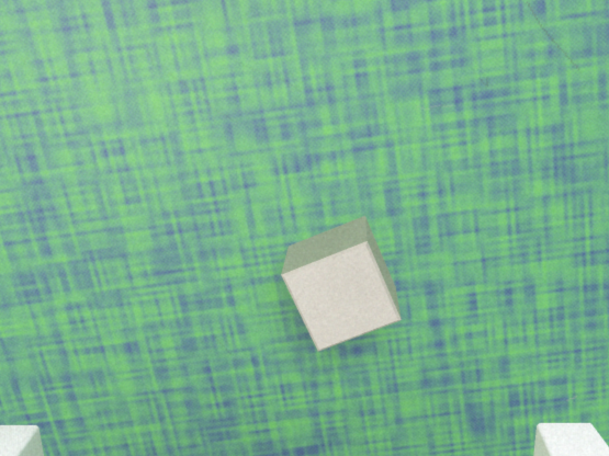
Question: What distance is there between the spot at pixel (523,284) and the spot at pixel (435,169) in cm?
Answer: 5.5

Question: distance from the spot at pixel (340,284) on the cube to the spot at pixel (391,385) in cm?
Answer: 6.4

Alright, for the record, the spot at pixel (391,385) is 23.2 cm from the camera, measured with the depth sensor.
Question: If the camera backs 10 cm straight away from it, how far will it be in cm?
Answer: 33.2

